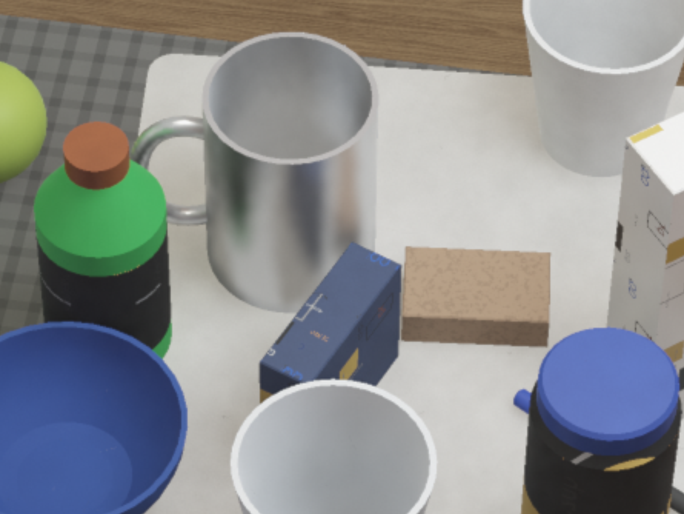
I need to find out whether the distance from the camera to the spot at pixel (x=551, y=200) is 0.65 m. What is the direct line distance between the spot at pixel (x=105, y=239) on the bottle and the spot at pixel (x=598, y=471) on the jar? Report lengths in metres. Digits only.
0.26
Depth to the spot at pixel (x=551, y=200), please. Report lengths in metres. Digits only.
1.81
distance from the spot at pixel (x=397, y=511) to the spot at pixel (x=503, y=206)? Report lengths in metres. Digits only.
0.22
